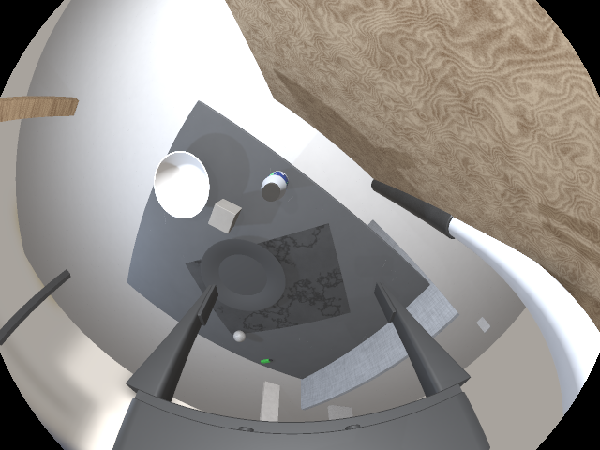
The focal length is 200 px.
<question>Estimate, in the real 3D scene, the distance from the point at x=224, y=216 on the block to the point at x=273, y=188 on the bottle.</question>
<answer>16cm.</answer>
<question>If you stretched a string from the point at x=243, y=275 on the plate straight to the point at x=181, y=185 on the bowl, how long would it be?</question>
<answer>29cm.</answer>
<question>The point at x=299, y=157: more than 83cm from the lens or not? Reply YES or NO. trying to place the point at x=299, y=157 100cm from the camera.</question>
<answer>YES.</answer>
